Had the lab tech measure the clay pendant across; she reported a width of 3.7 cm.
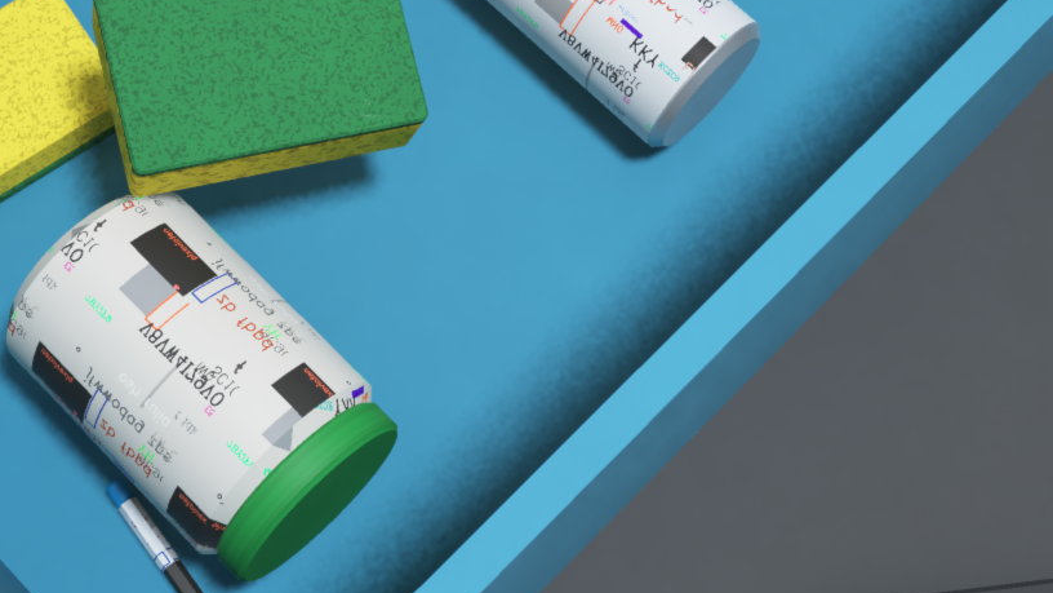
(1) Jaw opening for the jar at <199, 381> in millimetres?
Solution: 87
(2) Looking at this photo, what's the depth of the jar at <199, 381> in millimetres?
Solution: 580
